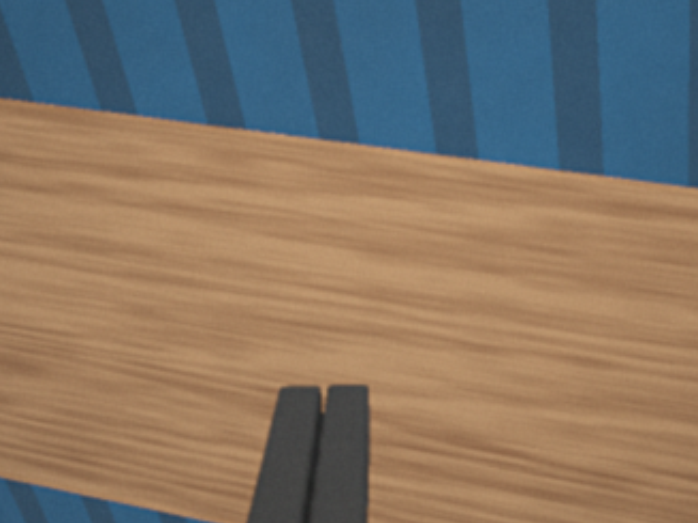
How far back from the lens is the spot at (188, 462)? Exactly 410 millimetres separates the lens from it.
410 millimetres
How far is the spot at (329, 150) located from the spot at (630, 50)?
140 millimetres
